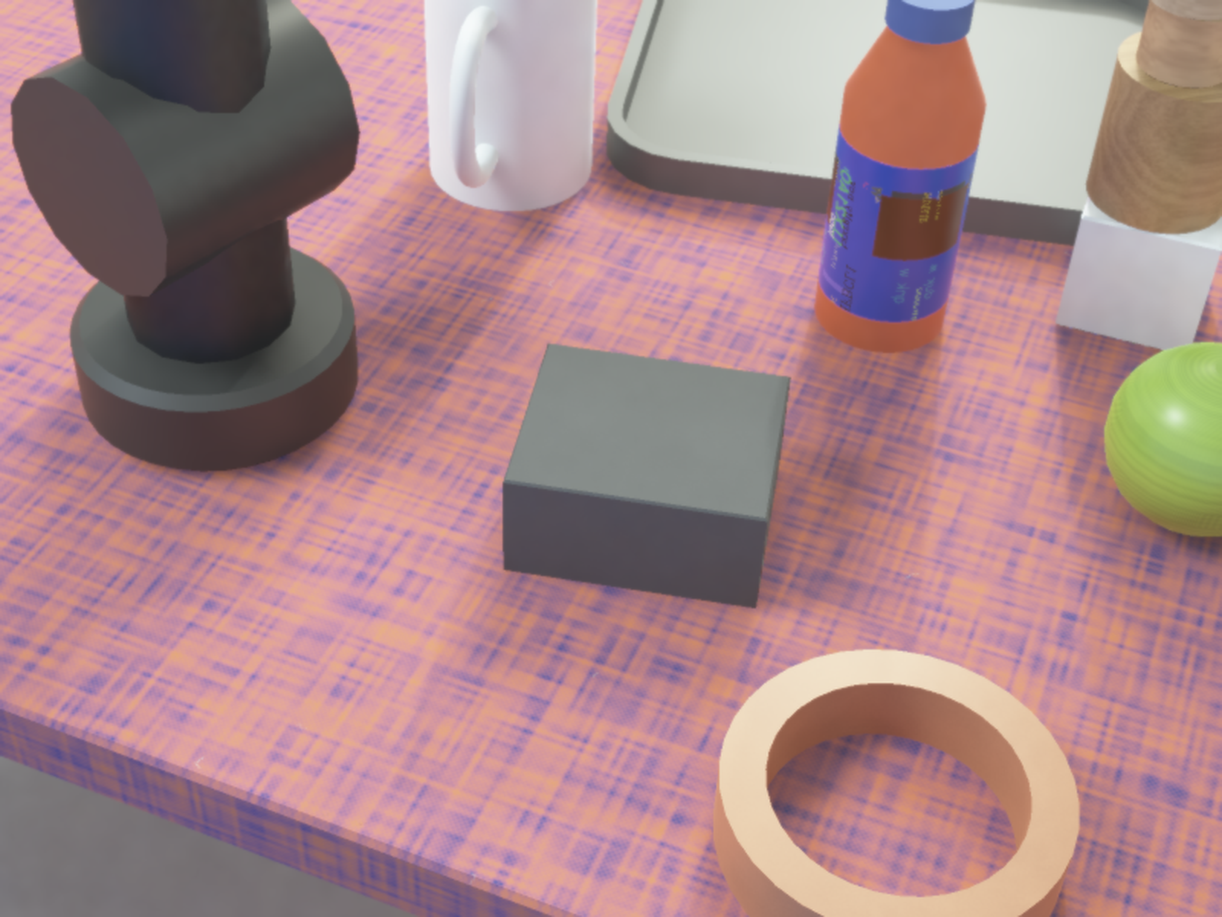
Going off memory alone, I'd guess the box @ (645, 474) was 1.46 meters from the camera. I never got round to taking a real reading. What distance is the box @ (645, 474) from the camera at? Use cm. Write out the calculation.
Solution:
True size ~ 8.5 cm
Opposite edges: (512, 453), (773, 492)
Apparent size = sqrt((773 - 512)**2 + (492 - 453)**2) = 264 px
Focal length ~ 1850 px
Depth = focal length * true size / apparent size = 1850 * 8.5 / 264 = 59.6 cm
